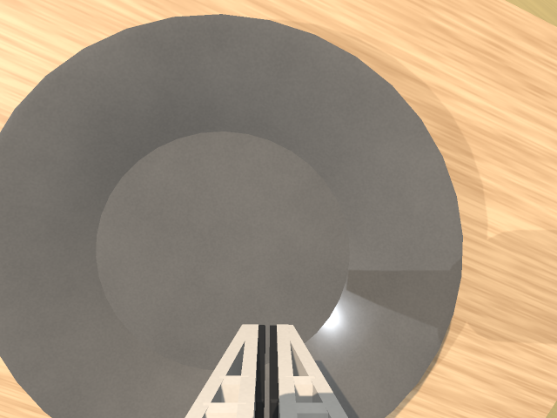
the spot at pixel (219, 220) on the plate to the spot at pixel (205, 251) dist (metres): 0.011
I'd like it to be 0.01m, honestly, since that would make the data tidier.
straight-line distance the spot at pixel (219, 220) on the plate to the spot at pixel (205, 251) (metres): 0.011
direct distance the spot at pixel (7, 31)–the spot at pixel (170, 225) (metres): 0.074
